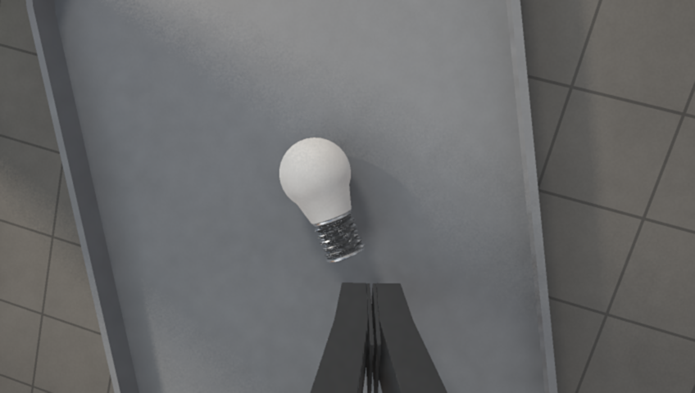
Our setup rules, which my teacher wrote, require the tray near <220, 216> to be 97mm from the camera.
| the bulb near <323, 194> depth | 162mm |
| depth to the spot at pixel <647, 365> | 177mm |
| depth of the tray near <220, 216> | 192mm |
